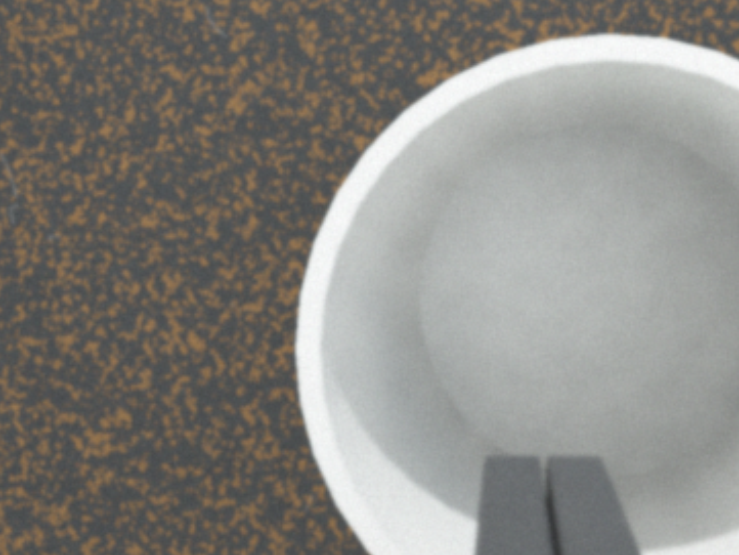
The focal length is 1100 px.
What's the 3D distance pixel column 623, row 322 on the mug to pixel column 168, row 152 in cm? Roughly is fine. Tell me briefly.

Estimated: 11 centimeters.

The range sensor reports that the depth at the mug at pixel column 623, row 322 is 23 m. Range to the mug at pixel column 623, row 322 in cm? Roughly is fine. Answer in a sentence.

That 23 m doesn't fit this picture. I'd estimate 23 centimeters.

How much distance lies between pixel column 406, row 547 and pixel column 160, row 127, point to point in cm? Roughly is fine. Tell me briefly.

approx 13 centimeters

